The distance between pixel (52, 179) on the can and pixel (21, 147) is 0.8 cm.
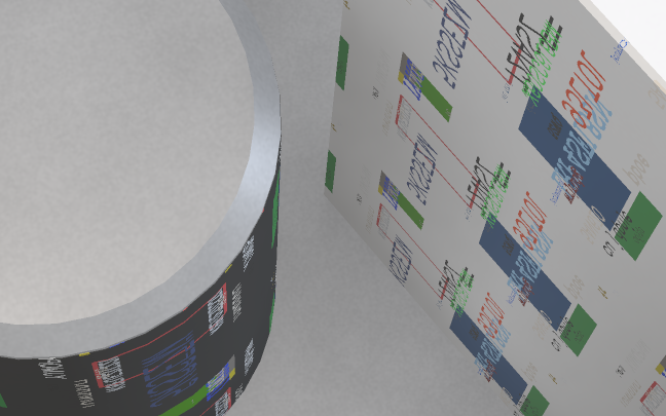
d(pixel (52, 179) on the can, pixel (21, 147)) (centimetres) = 0.8
